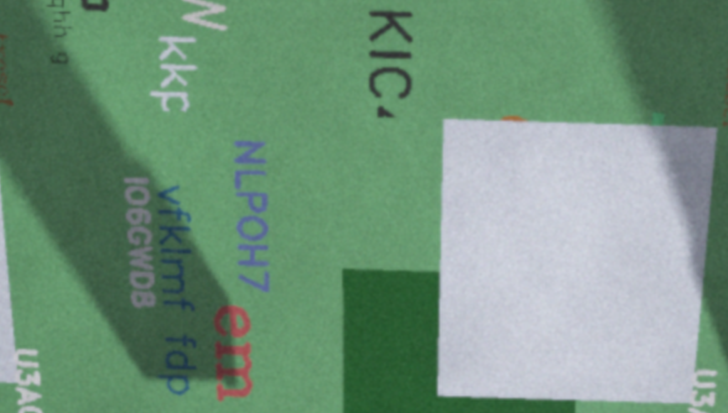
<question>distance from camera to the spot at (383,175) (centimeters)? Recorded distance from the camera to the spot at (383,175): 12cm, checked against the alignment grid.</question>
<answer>12cm</answer>
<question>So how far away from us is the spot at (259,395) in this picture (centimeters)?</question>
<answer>13cm</answer>
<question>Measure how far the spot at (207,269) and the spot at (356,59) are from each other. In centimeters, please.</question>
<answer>4cm</answer>
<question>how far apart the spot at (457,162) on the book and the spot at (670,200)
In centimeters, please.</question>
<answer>3cm</answer>
